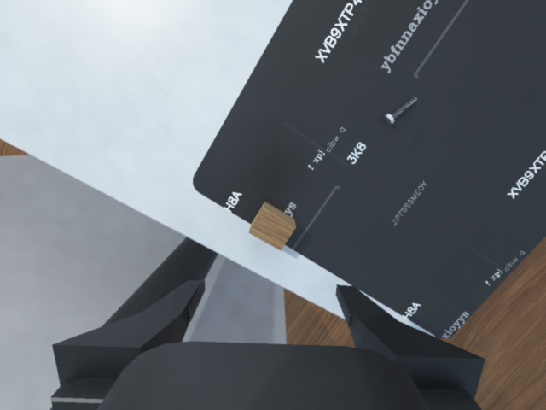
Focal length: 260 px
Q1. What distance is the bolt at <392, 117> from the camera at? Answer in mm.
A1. 238 millimeters

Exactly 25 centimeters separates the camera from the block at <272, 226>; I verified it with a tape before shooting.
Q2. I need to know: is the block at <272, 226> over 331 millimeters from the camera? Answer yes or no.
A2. No

